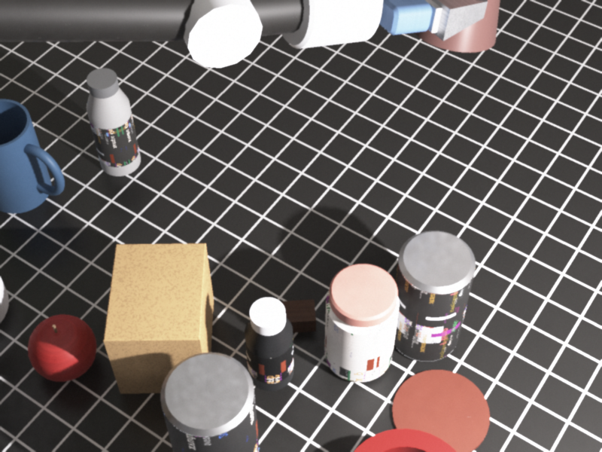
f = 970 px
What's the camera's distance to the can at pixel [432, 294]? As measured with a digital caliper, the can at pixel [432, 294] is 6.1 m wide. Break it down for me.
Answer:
6.1 m can't be right, so I'll go by the picture.
Actual span ≈ 6.1 cm
Opposite edges: (397, 291), (467, 301)
Span in pixels = √((467 − 397)² + (301 − 291)²) = 71 px
Distance from the camera = focal length × actual span ÷ span in pixels = 970 × 6.1 ÷ 71 = 83.3 cm
